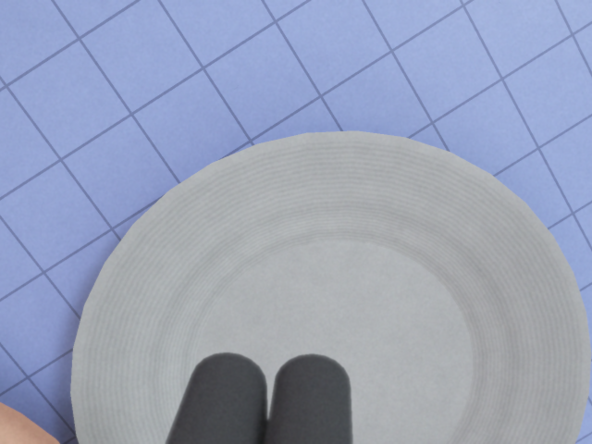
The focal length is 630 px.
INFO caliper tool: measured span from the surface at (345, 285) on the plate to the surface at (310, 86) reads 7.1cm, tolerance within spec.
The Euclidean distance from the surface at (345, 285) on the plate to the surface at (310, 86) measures 7.1cm.
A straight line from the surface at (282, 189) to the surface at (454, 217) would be 6cm long.
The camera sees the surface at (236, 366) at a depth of 10.3cm.
